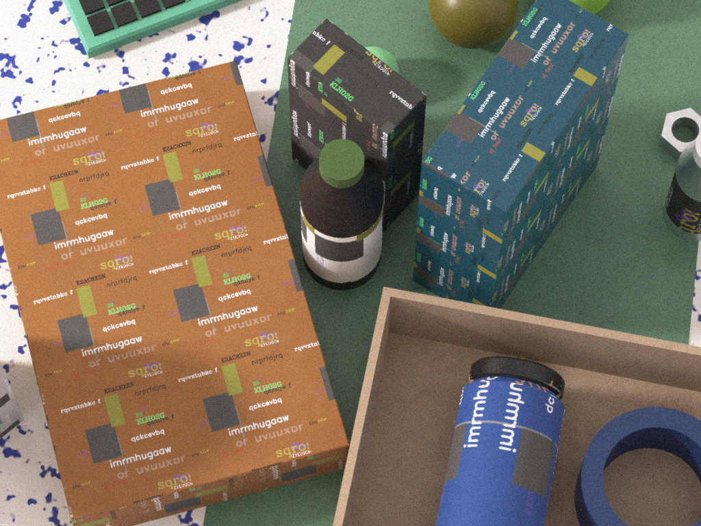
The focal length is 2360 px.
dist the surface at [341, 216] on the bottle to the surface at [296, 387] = 0.12 meters
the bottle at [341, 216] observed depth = 1.59 meters
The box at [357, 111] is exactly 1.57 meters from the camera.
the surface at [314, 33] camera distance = 1.59 meters
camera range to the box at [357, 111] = 1.57 meters
